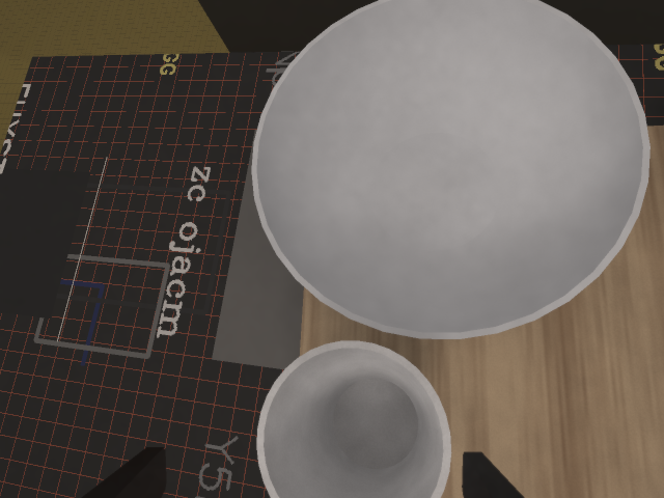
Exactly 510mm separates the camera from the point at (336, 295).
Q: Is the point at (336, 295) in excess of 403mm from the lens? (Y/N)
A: Y.
